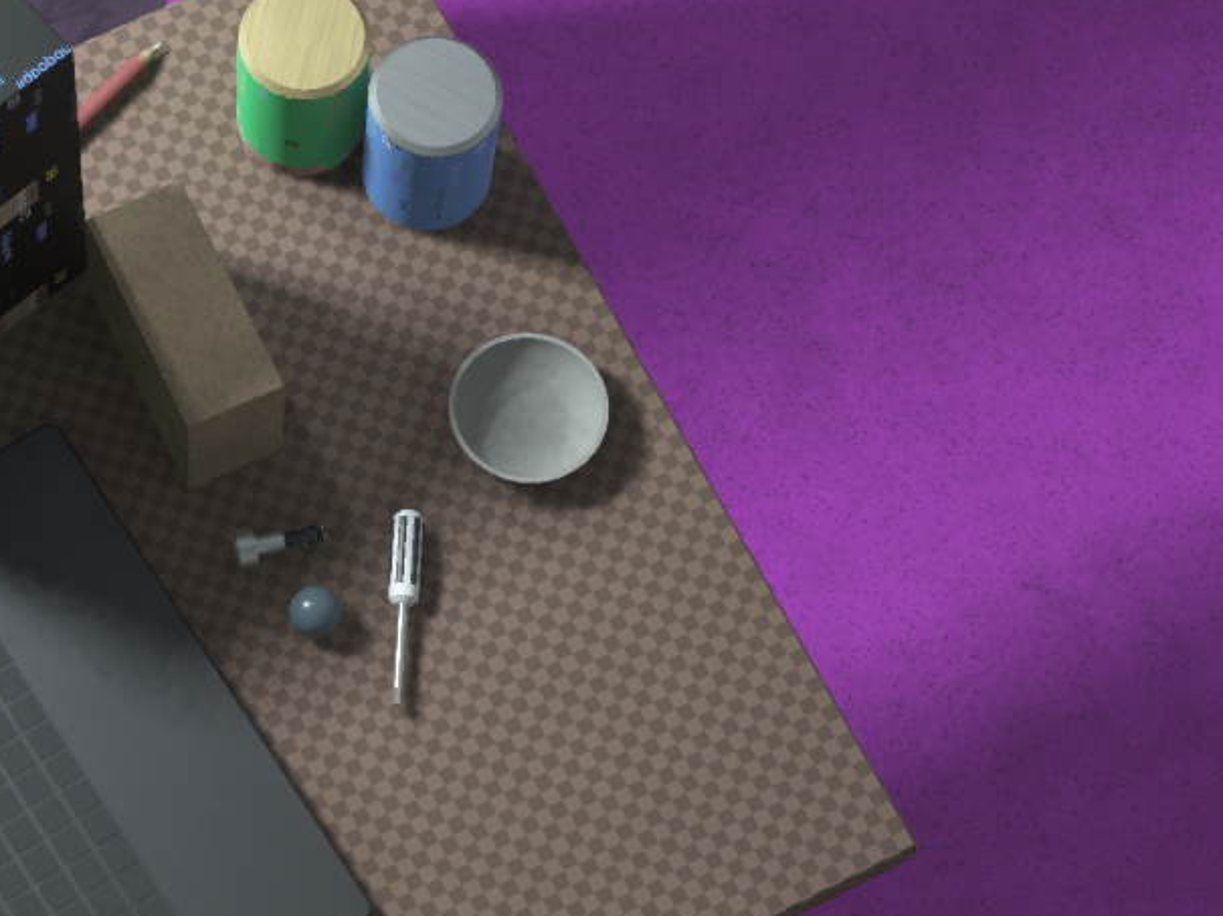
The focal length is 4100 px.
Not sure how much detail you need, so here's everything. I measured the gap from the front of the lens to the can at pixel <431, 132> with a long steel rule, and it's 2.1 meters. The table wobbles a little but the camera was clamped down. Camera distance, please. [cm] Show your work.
Distance from the camera = 210.0 cm (as stated)
So the depth is 210.0 cm.
